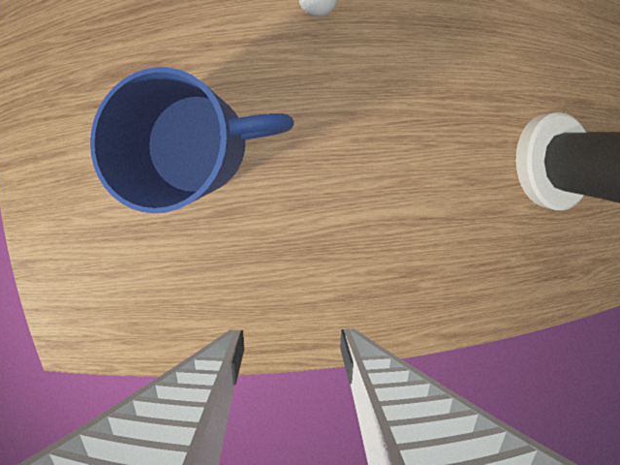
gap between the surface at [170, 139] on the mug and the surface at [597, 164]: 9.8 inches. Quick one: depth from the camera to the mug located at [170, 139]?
8 inches
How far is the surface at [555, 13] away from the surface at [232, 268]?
12.1 inches
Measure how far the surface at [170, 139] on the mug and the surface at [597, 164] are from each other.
9.8 inches
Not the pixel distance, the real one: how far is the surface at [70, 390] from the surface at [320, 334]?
36.8 inches
